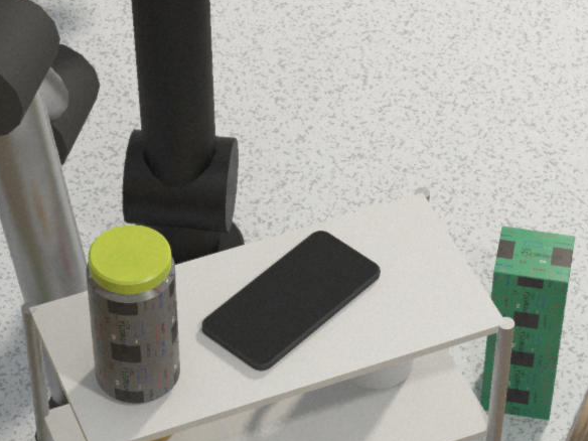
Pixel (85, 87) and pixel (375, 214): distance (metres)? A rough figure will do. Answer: 0.3 m.
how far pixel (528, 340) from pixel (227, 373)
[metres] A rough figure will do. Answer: 0.5 m.
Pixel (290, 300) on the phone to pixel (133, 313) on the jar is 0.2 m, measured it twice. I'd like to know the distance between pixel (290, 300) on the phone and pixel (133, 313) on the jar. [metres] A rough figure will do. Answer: 0.2 m.
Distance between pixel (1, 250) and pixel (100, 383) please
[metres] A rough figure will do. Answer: 0.7 m.
